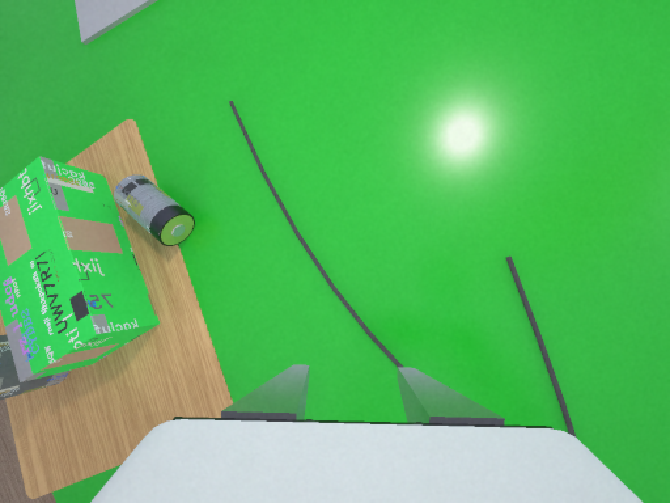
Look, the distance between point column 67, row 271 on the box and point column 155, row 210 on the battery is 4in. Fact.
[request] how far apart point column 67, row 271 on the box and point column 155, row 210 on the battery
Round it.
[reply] 4in
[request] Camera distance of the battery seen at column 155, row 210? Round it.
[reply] roughly 14in
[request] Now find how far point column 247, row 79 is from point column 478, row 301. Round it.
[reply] roughly 13in
